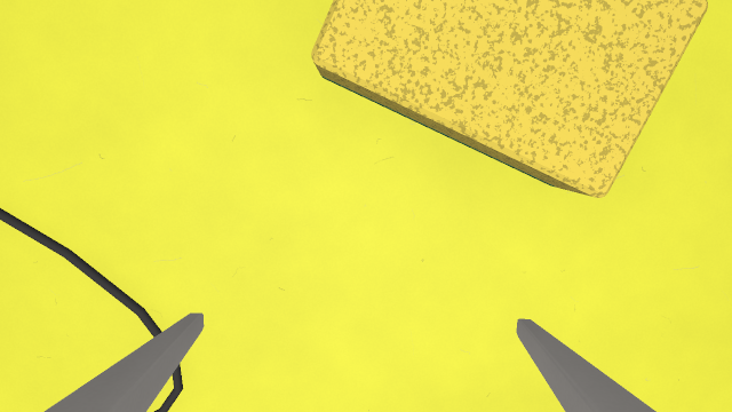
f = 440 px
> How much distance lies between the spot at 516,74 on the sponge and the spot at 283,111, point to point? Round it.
9 cm
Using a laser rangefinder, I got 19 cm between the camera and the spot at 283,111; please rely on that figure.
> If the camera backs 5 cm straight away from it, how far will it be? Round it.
24 cm
